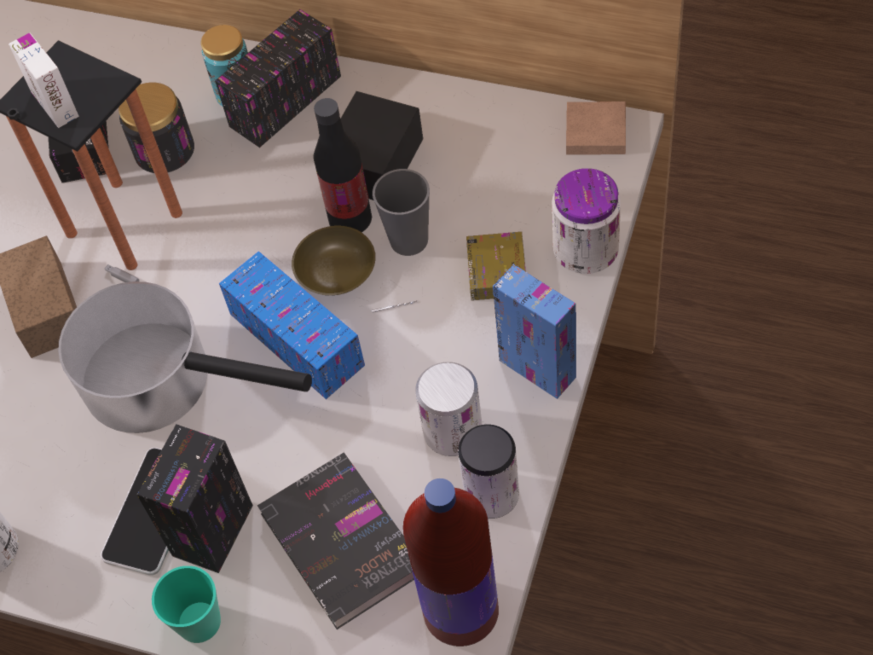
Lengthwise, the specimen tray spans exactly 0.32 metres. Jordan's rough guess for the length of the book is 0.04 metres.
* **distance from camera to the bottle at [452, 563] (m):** 1.49
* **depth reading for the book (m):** 1.74
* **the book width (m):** 0.12
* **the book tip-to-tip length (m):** 0.18
